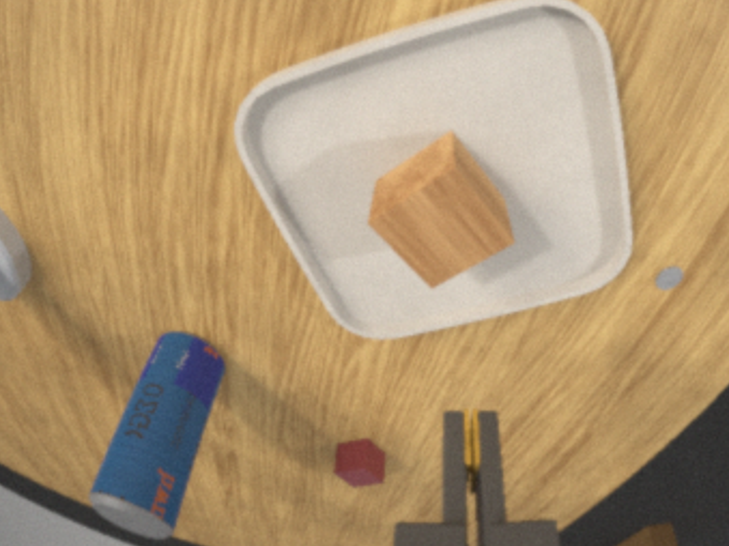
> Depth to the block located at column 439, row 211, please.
about 19.1 centimeters
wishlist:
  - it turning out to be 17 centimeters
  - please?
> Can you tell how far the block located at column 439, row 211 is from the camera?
about 19.1 centimeters
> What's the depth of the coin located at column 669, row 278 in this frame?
about 24.6 centimeters
